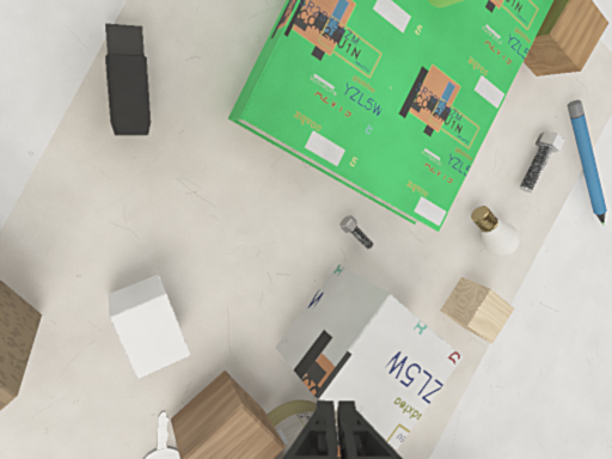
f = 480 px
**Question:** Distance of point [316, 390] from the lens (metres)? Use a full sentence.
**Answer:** The distance from the camera to point [316, 390] is 0.253 meters.

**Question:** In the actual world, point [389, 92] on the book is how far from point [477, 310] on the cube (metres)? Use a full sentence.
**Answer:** Measured point to point, point [389, 92] on the book and point [477, 310] on the cube are 0.161 meters apart.

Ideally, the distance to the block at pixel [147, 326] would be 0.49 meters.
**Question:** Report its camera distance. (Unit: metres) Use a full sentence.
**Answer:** The distance between the lens and the block at pixel [147, 326] is 0.237 meters.

